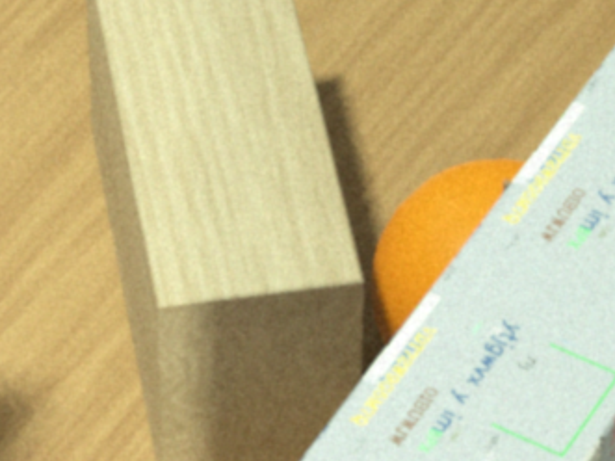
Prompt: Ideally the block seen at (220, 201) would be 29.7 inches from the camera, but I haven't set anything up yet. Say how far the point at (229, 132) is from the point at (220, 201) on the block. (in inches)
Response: The Euclidean distance from the point at (220, 201) on the block to the point at (229, 132) measures 1.1 inches.

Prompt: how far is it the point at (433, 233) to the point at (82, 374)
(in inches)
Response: A string stretched from the point at (433, 233) to the point at (82, 374) would measure 5 inches.

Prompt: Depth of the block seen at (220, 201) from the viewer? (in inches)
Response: In camera coordinates, the block seen at (220, 201) has a depth of 47.6 inches.

